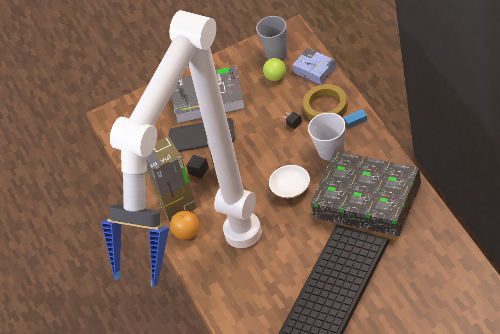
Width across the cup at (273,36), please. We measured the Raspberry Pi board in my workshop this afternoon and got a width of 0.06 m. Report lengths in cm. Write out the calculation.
Distance from the camera ≈ 396.4 cm
Opposite edges: (259, 39), (286, 37)
Apparent size = sqrt((286 - 259)^2 + (39 - 37)^2) = 27 px
Focal length ≈ 1600 px
Real size = distance from the camera * apparent size / focal length = 396.4 * 27 / 1600 = 6.7 cm
